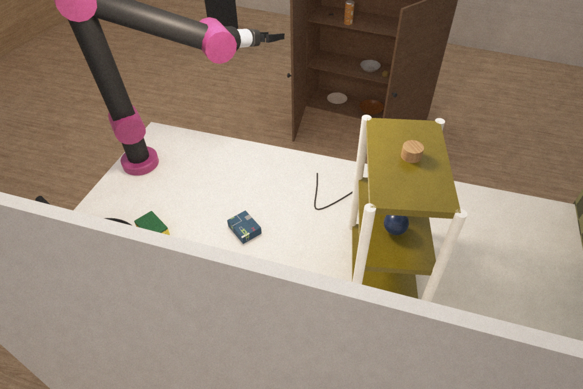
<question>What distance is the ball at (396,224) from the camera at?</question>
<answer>Approximately 974 mm.</answer>
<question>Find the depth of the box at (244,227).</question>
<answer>Approximately 1267 mm.</answer>
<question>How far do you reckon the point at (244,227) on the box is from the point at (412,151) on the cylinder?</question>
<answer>Approximately 569 mm.</answer>
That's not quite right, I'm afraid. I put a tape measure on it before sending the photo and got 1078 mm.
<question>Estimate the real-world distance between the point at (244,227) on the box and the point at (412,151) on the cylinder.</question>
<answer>1078 mm.</answer>
